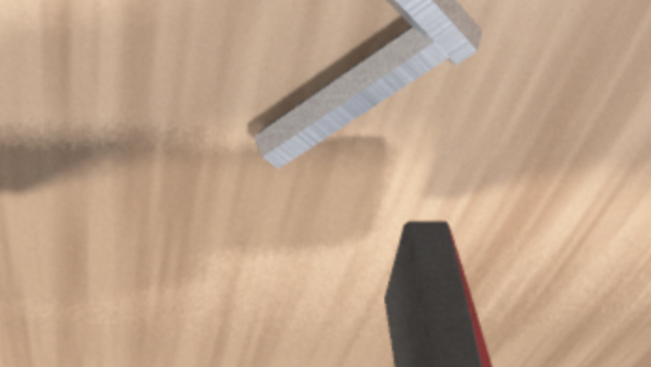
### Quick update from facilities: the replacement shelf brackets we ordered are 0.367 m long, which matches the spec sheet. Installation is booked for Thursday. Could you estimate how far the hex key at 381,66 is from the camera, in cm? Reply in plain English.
The range from the camera to the hex key at 381,66 is 12.8 cm.

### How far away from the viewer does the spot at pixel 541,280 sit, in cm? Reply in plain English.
The spot at pixel 541,280 has a depth from the camera of 18.9 cm.

